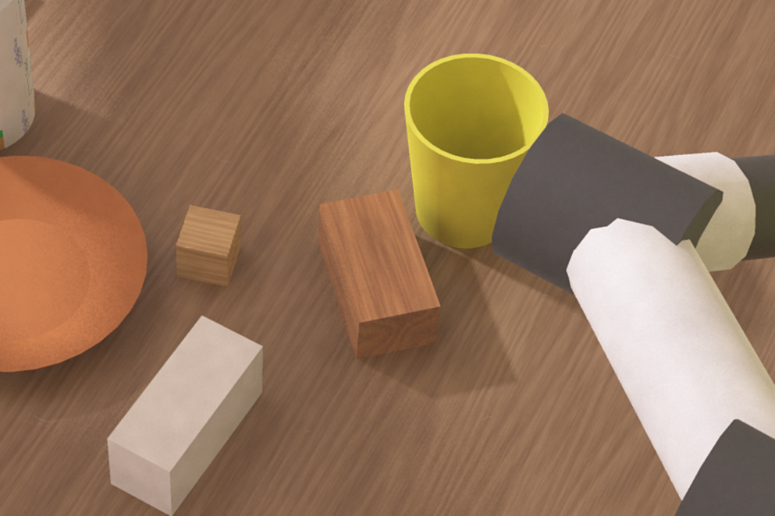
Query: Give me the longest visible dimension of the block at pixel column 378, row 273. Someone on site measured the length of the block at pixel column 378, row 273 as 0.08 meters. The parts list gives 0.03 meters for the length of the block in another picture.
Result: 0.08 meters
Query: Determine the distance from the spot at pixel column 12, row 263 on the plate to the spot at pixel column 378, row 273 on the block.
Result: Around 0.19 meters
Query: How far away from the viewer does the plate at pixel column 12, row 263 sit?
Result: Around 1.16 meters
